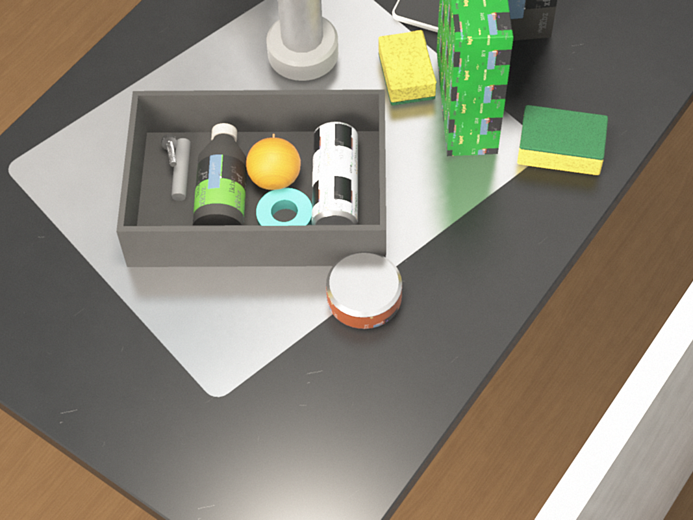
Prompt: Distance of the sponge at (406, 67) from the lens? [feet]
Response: 5.4 feet

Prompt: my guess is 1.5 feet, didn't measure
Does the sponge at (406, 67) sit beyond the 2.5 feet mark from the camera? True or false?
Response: true

